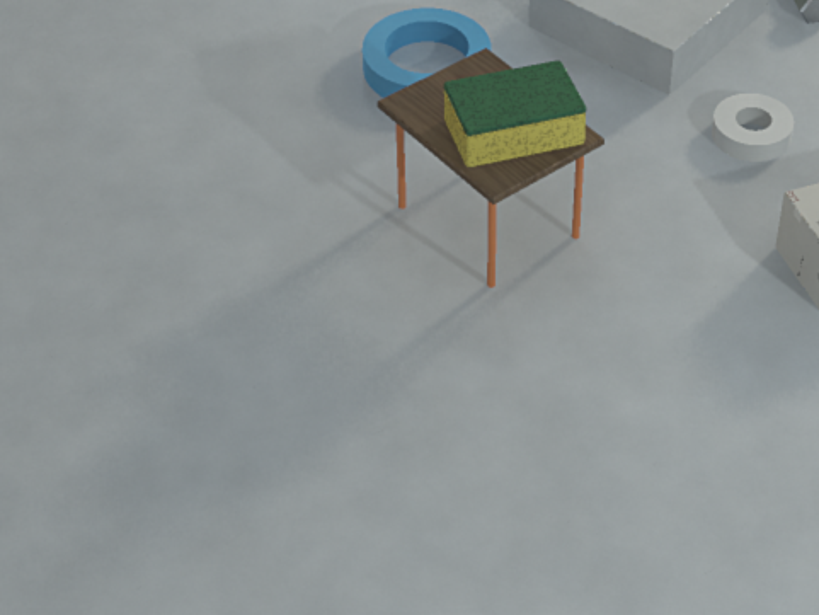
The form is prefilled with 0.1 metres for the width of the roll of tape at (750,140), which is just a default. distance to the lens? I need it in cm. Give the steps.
Physical size ≈ 7.0 cm
Opposite edges: (712, 127), (792, 127)
Size in pixels = 792 - 712 = 80 px
Focal length ≈ 1850 px
Depth = focal length · physical size / size in pixels = 1850 · 7.0 / 80 = 161.9 cm
